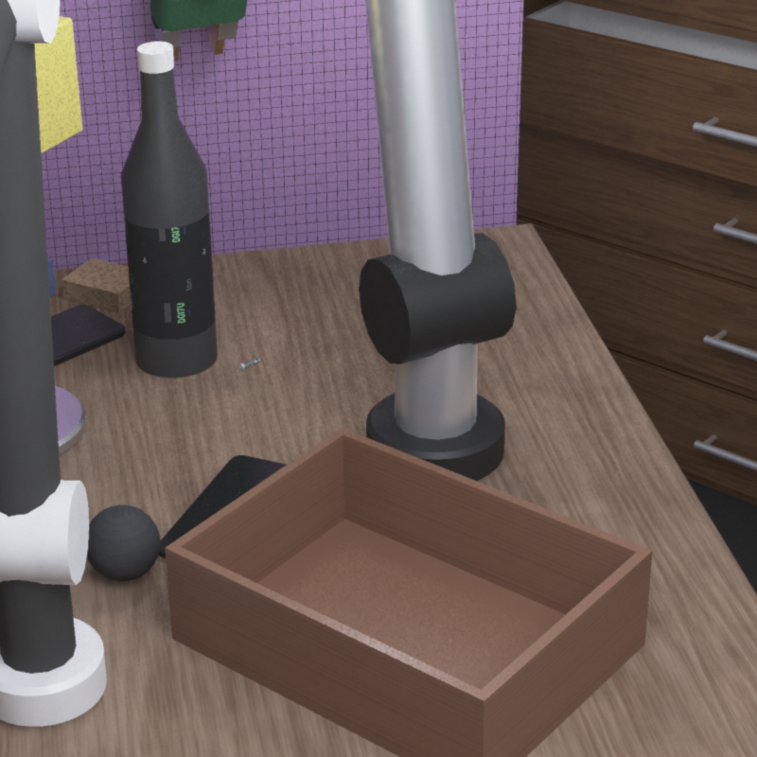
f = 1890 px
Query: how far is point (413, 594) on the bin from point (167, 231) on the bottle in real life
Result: ~0.41 m
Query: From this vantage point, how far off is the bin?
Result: ~1.41 m
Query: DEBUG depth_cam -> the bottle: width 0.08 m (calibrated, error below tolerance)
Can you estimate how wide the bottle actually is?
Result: 0.08 m
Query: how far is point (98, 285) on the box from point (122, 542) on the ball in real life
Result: ~0.52 m
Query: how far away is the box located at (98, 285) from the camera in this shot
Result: ~2 m
